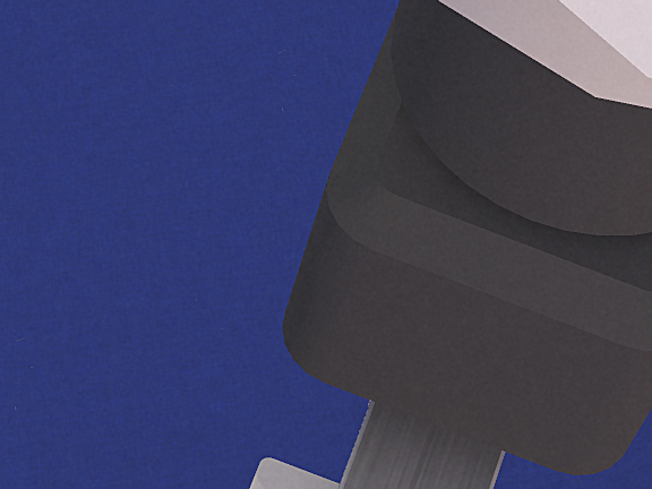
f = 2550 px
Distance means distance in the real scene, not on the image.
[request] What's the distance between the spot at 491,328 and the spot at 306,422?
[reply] 1353 mm
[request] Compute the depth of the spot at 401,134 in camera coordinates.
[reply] 273 mm
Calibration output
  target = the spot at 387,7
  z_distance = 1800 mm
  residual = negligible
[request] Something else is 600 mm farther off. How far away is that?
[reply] 2400 mm
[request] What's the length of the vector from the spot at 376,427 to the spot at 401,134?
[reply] 41 mm
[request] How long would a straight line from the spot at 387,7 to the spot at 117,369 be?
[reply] 352 mm
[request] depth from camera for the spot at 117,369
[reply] 1620 mm
